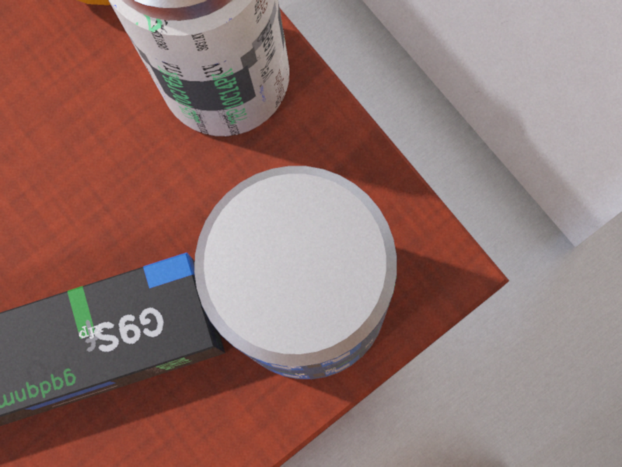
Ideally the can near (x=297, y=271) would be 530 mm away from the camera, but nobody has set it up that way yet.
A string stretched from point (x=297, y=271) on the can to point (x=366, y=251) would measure 26 mm.
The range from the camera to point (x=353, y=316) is 354 mm.
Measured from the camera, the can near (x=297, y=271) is 358 mm away.
